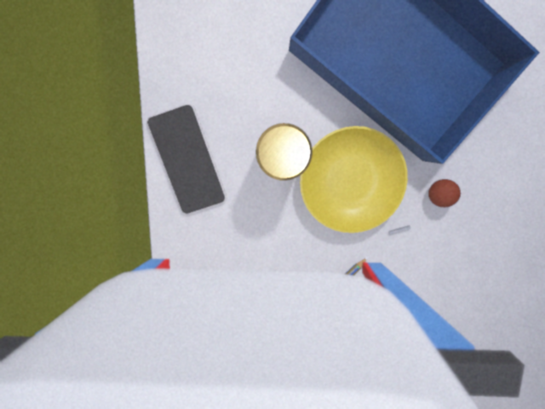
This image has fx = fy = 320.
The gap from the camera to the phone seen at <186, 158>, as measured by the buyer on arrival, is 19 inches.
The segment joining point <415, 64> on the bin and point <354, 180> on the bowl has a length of 7.3 inches.
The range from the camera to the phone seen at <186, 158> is 19 inches.
